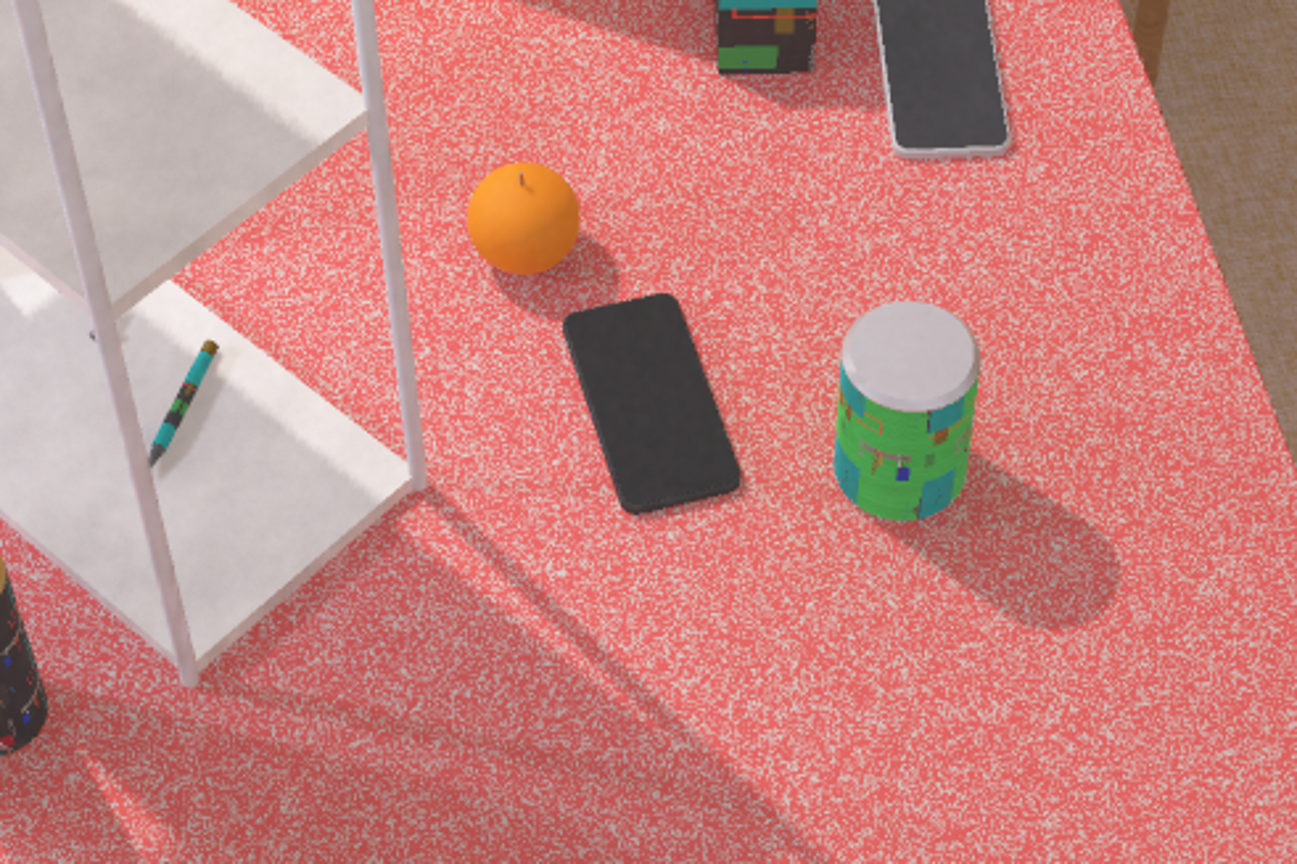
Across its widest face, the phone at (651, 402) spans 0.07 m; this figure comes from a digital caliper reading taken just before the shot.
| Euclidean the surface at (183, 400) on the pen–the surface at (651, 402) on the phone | 0.27 m |
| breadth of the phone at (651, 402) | 0.07 m |
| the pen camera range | 1.71 m |
